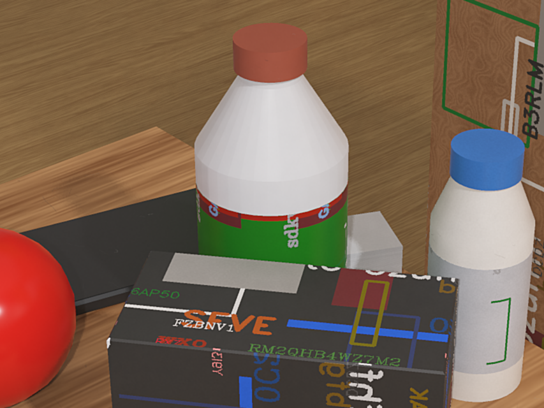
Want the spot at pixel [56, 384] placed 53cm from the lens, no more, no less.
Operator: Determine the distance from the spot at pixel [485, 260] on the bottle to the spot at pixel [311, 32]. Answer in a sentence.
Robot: Going straight from the spot at pixel [485, 260] on the bottle to the spot at pixel [311, 32] covers 247.9cm.
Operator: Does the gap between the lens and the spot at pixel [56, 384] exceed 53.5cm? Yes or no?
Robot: yes
